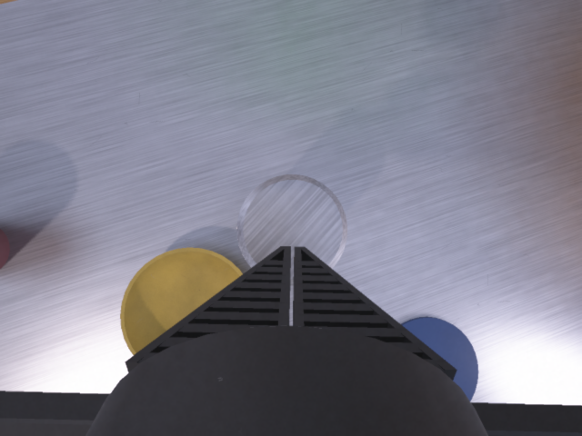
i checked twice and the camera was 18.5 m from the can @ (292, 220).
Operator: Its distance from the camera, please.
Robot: I think there's been a mix-up: it looks like 18.5 centimeters, not 18.5 m.
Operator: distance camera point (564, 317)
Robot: Approximately 32.8 centimeters
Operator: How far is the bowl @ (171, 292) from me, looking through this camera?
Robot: Approximately 28.9 centimeters
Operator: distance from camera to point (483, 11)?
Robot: Approximately 34.1 centimeters
